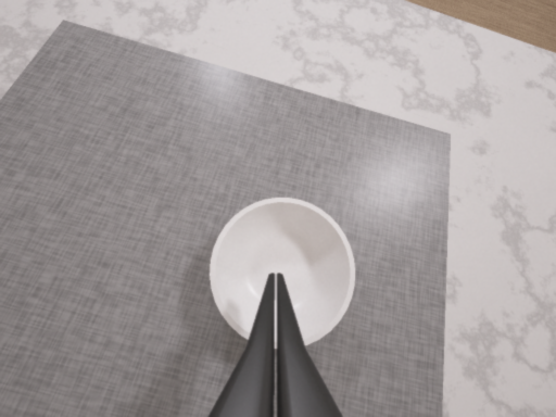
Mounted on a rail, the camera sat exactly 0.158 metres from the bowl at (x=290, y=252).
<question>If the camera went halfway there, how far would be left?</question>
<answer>0.079 metres.</answer>
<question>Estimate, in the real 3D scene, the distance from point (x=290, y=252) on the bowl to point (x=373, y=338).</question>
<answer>0.078 metres.</answer>
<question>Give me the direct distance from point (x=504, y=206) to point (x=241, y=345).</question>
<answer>0.234 metres.</answer>
